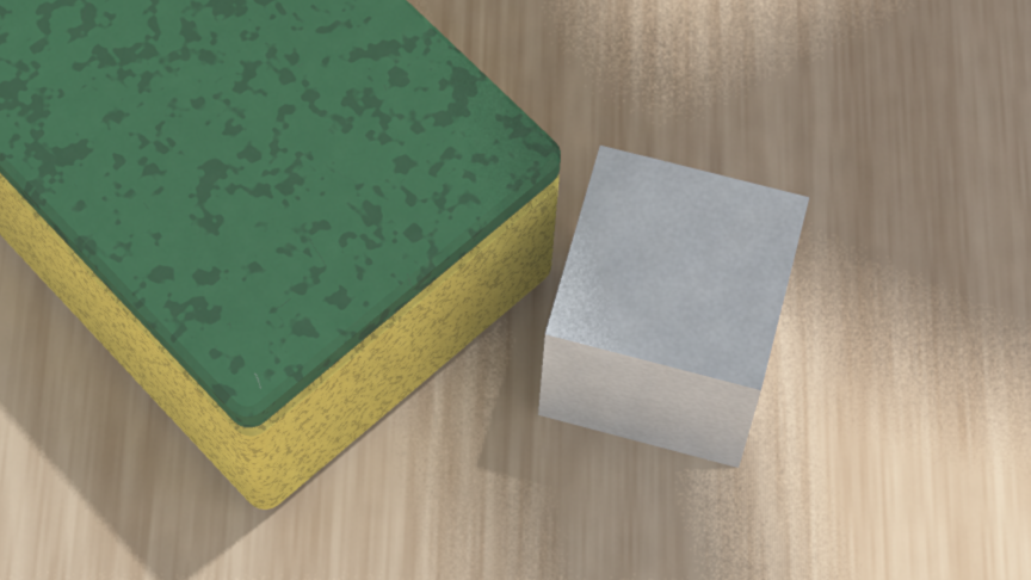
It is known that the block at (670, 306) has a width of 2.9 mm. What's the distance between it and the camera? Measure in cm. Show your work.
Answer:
2.9 mm can't be right, so I'll go by the picture.
Real size ≈ 2.9 cm
Edges: (561, 279), (774, 332)
Size in pixels = √((774 − 561)² + (332 − 279)²) = 219 px
Focal length ≈ 2620 px
Distance from the camera = focal length × real size ÷ size in pixels = 2620 × 2.9 ÷ 219 = 34.7 cm
